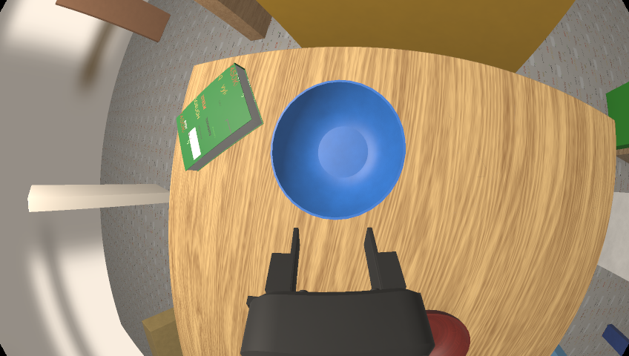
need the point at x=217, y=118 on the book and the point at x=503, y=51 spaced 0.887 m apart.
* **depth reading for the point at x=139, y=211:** 1.868 m
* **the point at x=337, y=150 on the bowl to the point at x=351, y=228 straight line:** 0.114 m
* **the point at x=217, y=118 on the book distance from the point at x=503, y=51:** 0.926 m
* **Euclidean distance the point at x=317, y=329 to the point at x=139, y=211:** 2.635 m
